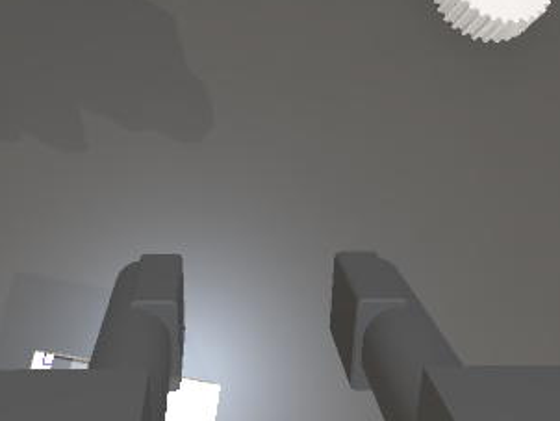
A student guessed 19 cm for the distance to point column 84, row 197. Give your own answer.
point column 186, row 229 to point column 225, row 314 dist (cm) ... 3
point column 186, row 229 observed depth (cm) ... 20
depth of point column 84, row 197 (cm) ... 20
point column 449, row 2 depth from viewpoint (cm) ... 25
